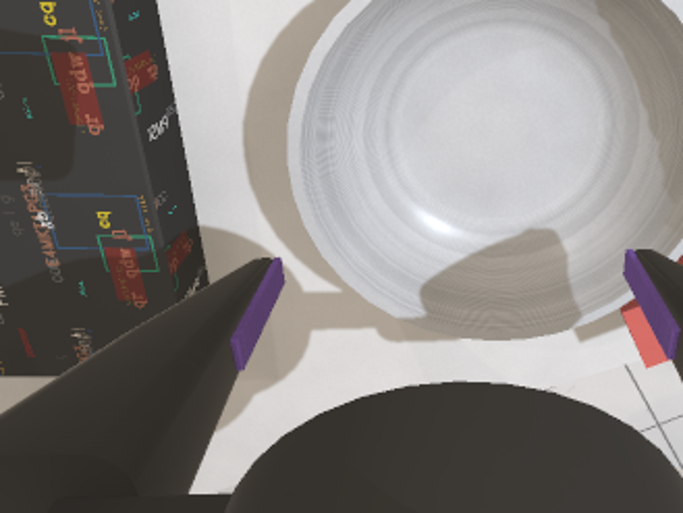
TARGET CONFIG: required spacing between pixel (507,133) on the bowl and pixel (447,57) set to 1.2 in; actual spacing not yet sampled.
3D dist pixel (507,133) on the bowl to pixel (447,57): 1.1 in
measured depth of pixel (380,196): 6.4 in
